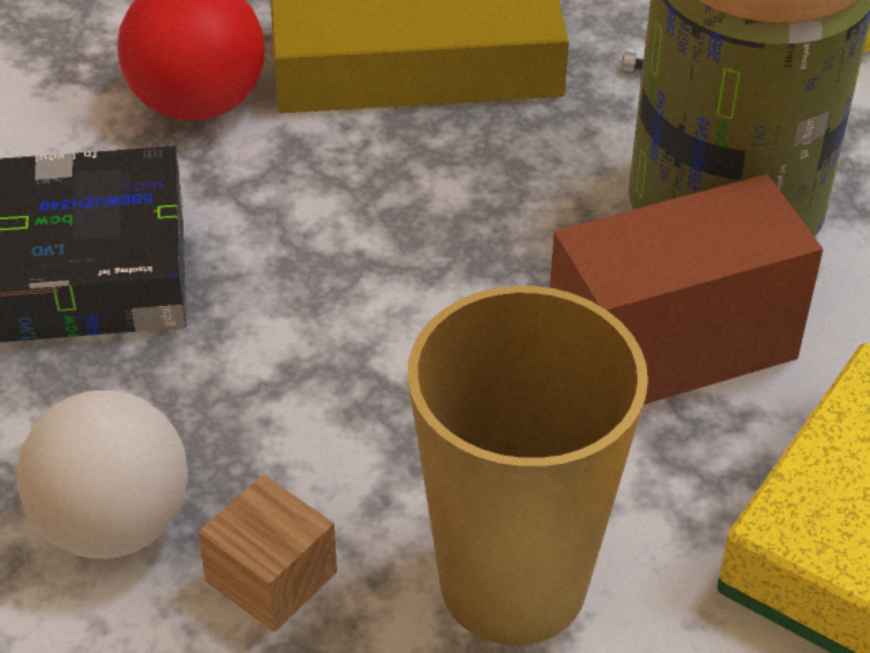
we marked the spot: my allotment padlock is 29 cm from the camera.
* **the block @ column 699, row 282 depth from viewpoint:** 62.9 cm
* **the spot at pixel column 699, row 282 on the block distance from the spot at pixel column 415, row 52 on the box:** 19.4 cm
